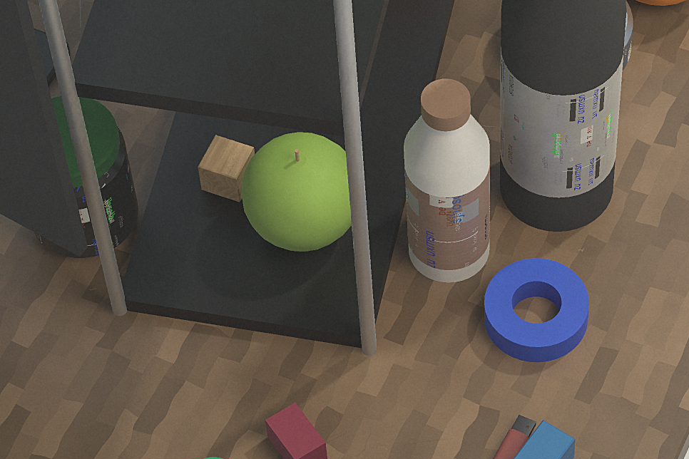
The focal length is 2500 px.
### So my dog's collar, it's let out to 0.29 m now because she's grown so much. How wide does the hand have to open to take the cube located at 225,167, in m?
0.03 m

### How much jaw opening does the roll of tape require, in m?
0.07 m

